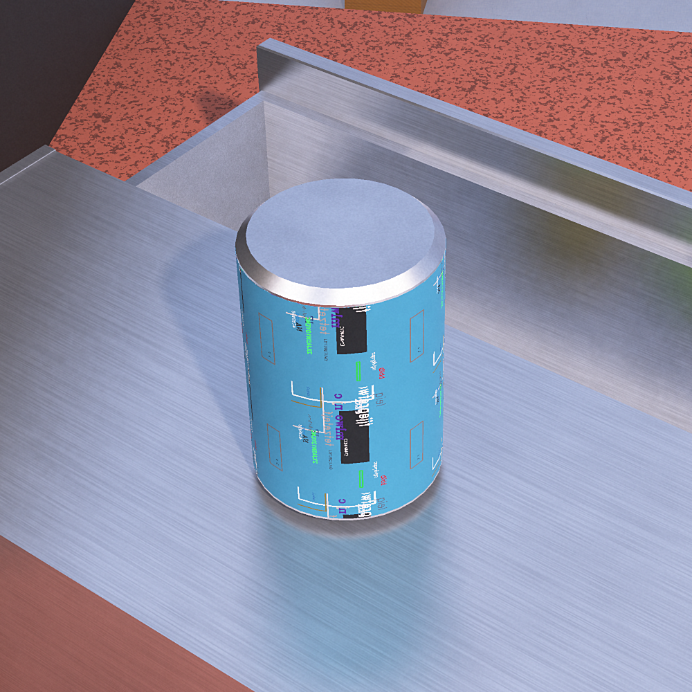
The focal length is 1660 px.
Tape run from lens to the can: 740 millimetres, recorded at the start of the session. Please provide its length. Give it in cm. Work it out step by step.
Depth = 74.0 cm (as stated)
Edge pixels: (340, 178), (340, 520)
Apparent size = 520 - 178 = 342 px
Actual size = depth * apparent size / focal length = 74.0 * 342 / 1660 = 15.2 cm
